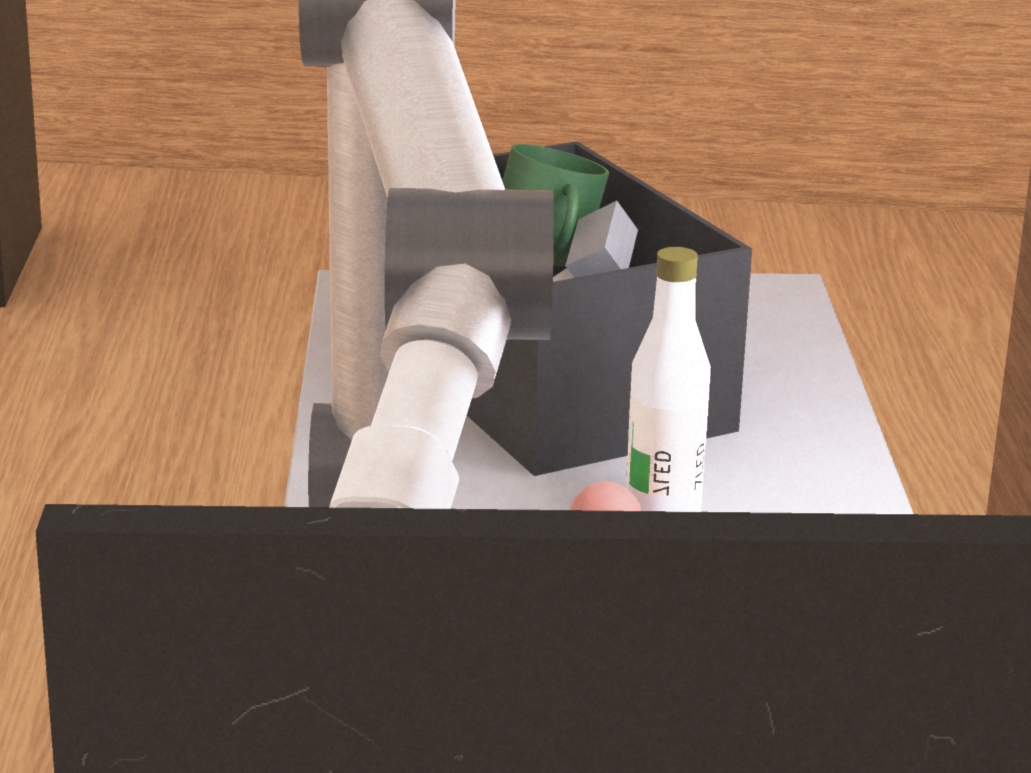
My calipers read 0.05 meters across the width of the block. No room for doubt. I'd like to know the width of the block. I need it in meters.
0.05

